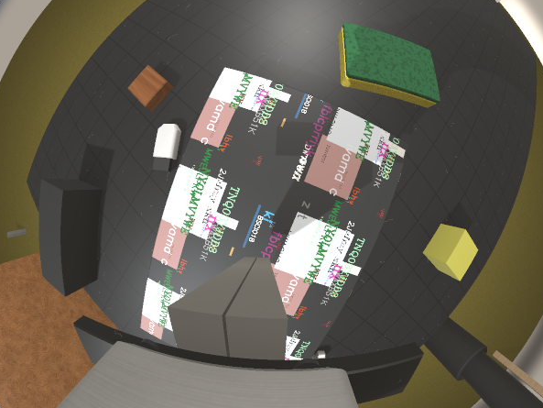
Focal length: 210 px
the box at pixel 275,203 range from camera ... 5.5 inches
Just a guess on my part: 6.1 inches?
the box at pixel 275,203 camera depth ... 5.5 inches
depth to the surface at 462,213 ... 7.7 inches
